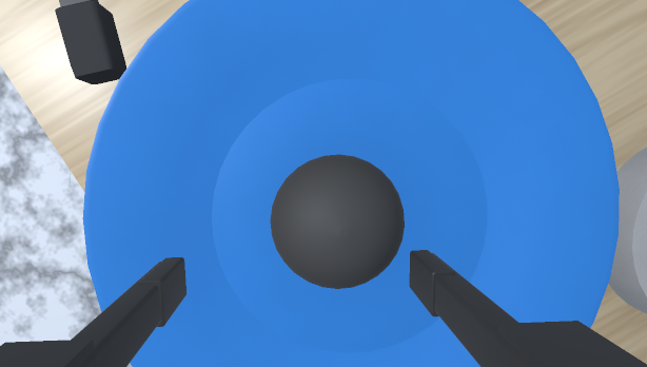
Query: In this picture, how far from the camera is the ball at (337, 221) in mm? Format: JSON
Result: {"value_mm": 138}
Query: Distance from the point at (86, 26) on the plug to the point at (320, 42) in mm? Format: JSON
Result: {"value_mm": 104}
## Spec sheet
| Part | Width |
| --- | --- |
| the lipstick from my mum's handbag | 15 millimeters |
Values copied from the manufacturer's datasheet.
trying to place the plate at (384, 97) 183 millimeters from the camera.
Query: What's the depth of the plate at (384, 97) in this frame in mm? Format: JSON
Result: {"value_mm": 193}
